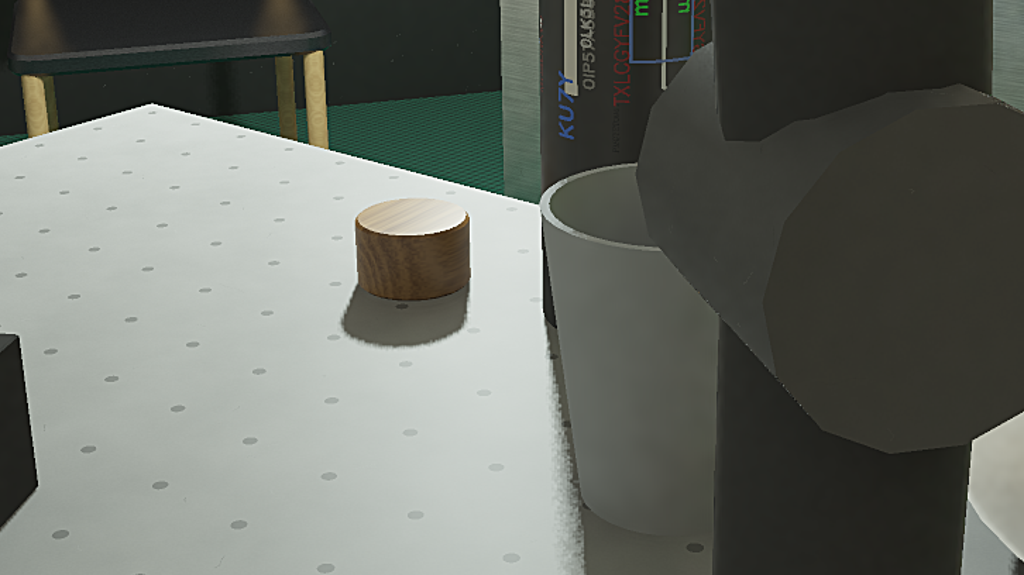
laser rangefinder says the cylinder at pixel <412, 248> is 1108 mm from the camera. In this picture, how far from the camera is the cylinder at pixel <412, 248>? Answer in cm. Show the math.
Distance from the camera: about 110.8 cm (from the question)
There's nothing to calculate: the depth is 110.8 cm.
